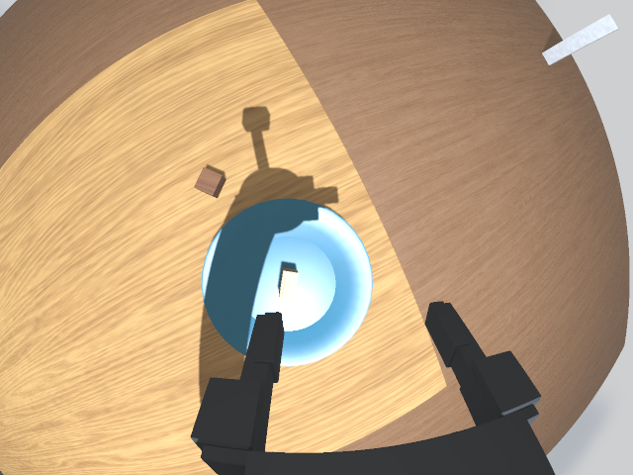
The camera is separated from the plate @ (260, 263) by 37.5 centimetres.
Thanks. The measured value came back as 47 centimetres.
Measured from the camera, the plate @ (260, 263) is 47 centimetres away.
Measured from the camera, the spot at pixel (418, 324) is 52.5 centimetres away.
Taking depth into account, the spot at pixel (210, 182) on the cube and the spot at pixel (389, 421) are 65.1 centimetres apart.
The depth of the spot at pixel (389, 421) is 52.3 centimetres.
